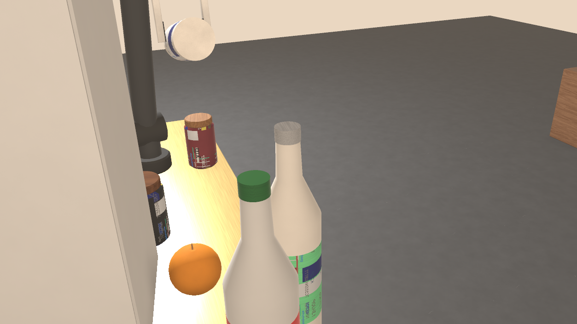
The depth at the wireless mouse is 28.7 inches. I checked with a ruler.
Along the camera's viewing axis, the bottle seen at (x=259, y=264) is 18 inches out.
